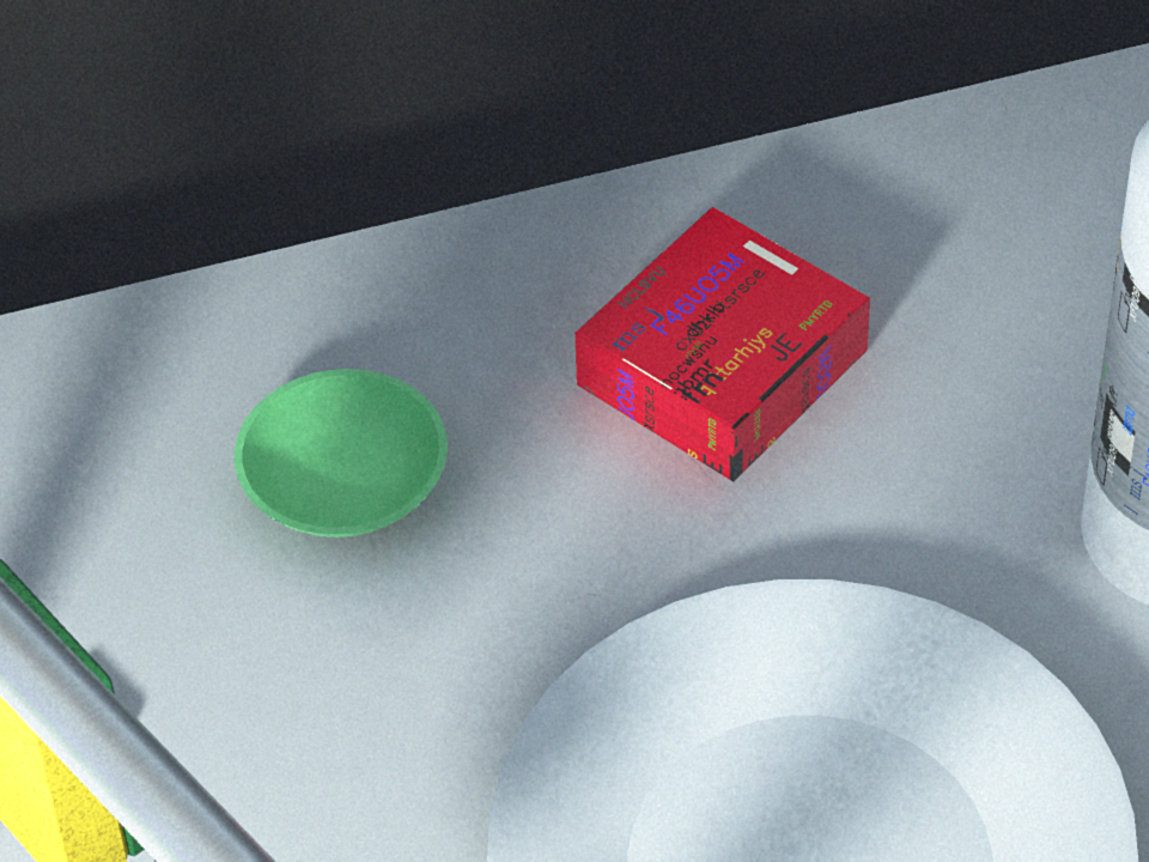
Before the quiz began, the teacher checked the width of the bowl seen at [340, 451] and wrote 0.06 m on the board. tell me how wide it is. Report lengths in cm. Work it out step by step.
Actual size ≈ 6.0 cm (as stated)
There's nothing to calculate: the width is 6.0 cm.
